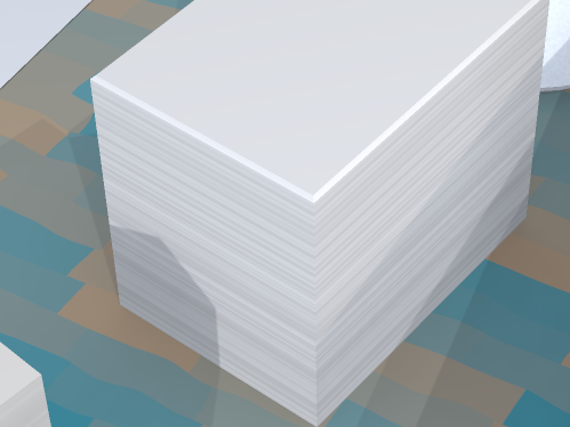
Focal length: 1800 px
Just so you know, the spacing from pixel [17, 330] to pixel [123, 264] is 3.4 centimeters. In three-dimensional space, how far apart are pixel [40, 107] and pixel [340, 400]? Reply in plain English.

13.7 centimeters

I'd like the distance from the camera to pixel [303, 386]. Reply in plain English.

42.3 centimeters.

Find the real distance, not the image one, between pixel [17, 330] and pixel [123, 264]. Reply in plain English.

I'll go with the given 3.4 centimeters.

